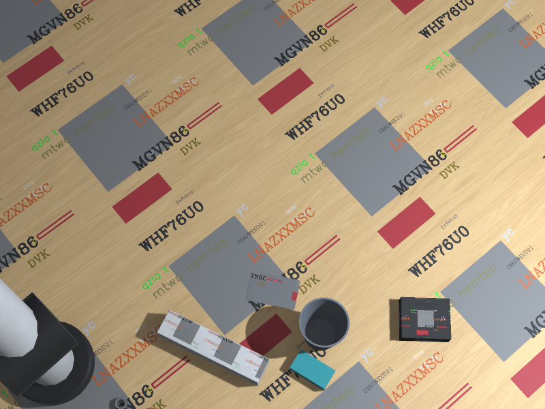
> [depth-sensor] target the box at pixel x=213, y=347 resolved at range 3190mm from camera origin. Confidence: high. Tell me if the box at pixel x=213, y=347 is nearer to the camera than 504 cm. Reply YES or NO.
YES.
